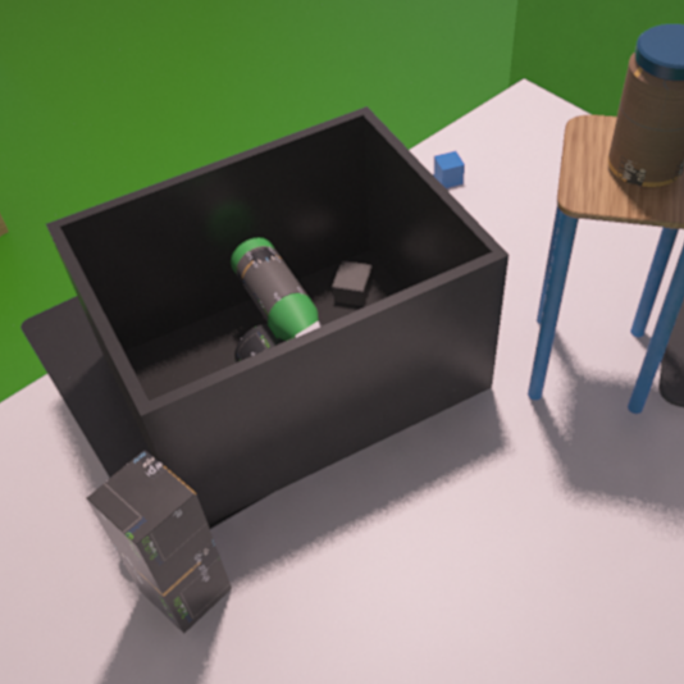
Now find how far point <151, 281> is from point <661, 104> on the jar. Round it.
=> 0.61 meters
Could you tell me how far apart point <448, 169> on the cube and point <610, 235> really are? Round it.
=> 0.25 meters
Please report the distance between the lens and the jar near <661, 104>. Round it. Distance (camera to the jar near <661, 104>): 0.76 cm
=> I think there's been a mix-up: it looks like 0.76 meters, not 0.76 cm.
